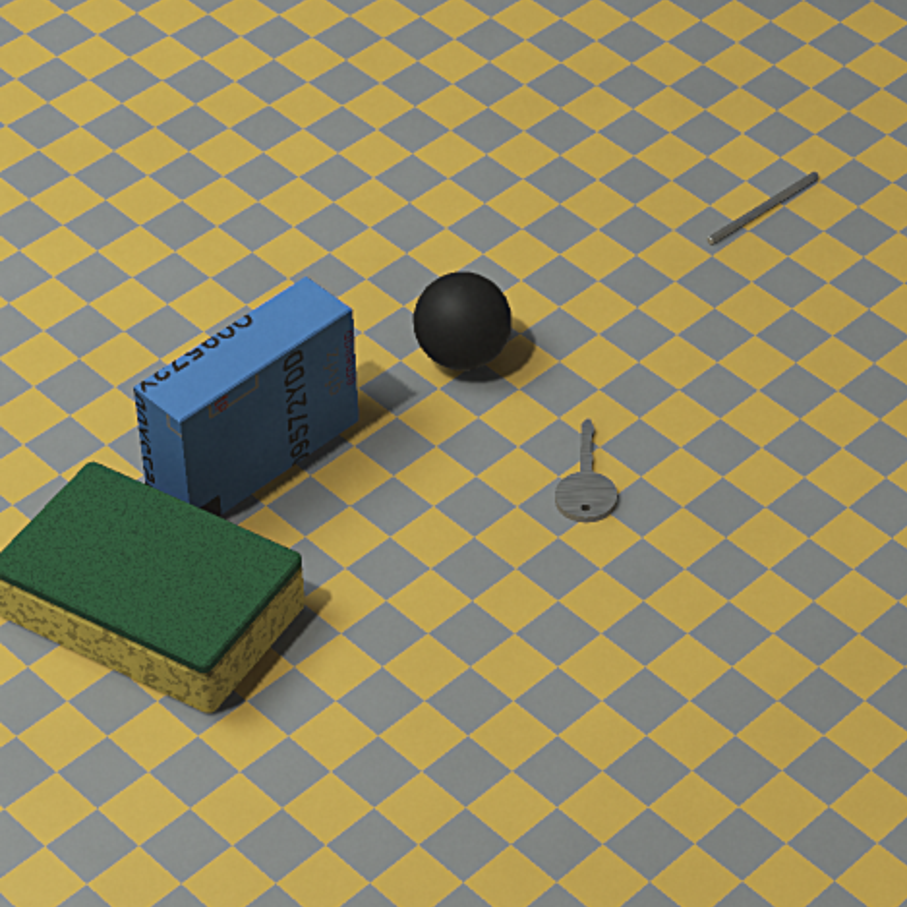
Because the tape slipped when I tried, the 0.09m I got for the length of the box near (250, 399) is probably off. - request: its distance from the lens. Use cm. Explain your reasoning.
Actual size: about 10.2 cm
Opposite edges: (144, 472), (353, 337)
Size in the image = sqrt((353 - 144)^2 + (472 - 337)^2) = 249 px
Focal length: about 3080 px
Distance = focal length * actual size / size in the image = 3080 * 10.2 / 249 = 126.2 cm
